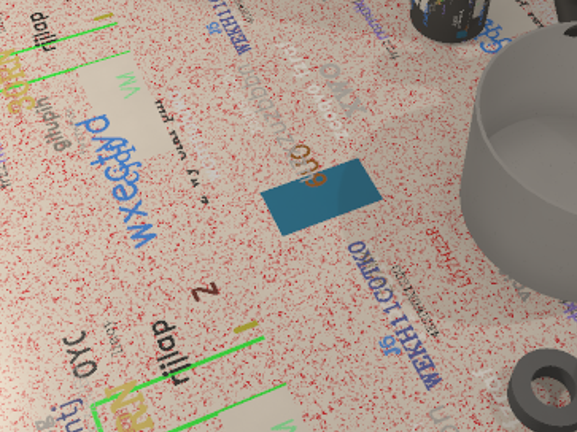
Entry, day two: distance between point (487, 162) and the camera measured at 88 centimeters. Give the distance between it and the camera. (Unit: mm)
880 millimetres

